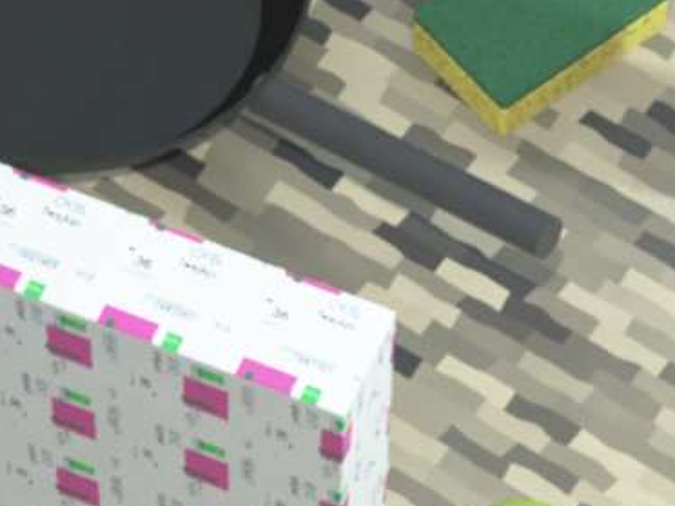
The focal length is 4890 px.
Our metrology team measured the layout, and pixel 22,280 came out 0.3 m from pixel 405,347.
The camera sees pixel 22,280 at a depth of 1.7 m.
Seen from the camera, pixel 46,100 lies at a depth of 2.1 m.
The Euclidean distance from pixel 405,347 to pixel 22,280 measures 0.3 m.
